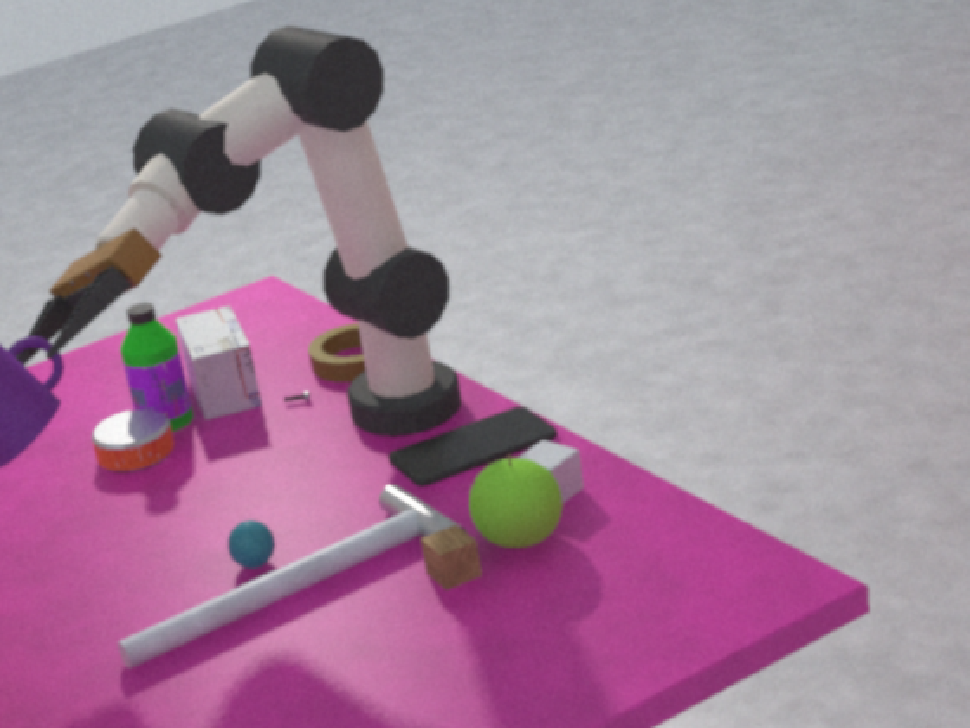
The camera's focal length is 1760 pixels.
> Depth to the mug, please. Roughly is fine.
The camera is 154 centimeters from the mug.
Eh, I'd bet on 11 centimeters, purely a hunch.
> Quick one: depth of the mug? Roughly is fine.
It's about 154 centimeters away.
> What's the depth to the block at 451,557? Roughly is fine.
Maybe 154 centimeters.
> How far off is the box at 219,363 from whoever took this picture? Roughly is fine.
Roughly 192 centimeters.
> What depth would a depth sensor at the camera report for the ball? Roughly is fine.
Close to 161 centimeters.
